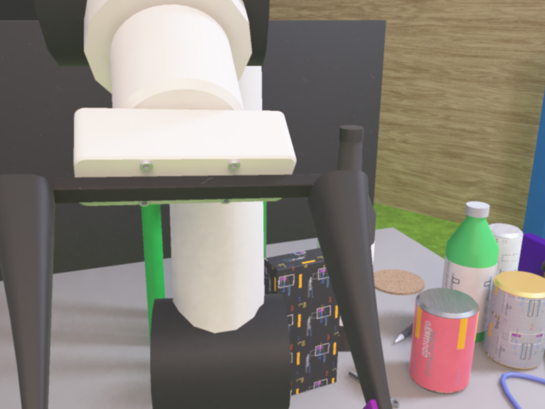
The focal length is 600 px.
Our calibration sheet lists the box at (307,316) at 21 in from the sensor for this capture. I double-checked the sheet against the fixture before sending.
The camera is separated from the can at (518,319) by 23 in.
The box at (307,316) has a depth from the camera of 21 in.
